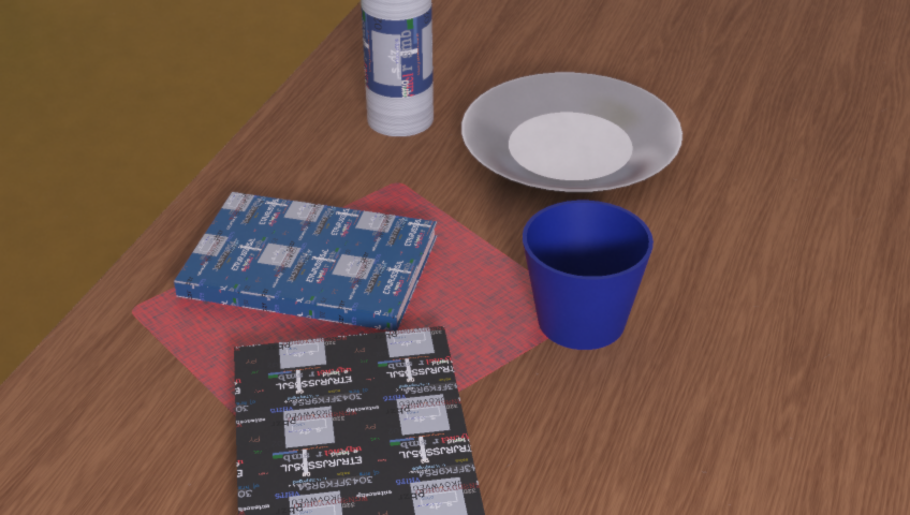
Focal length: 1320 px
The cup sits 978 mm from the camera.
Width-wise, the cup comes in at 83 mm.
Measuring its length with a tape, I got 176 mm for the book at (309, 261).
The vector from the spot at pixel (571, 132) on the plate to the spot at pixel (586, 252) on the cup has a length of 218 mm.
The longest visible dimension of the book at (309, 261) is 176 mm.
